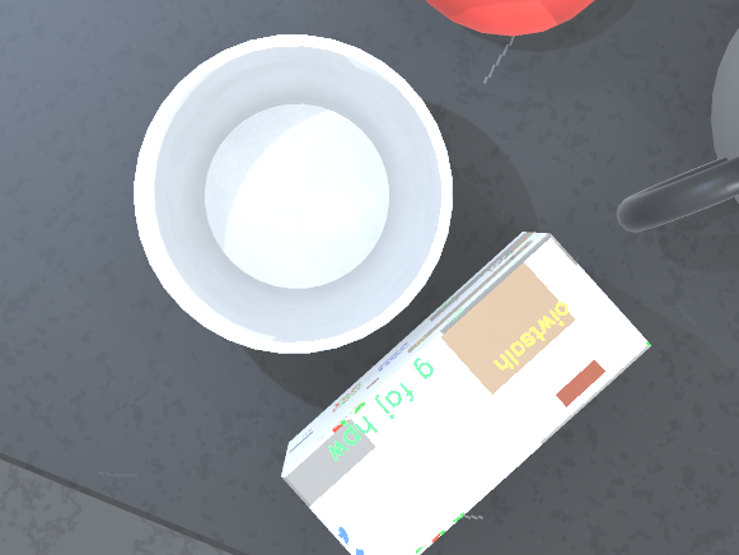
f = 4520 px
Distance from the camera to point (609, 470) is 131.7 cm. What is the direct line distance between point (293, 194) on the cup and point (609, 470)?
12.2 cm.
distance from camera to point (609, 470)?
131.7 cm.
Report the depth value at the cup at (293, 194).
131.1 cm.
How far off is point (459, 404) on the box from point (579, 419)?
18 cm.
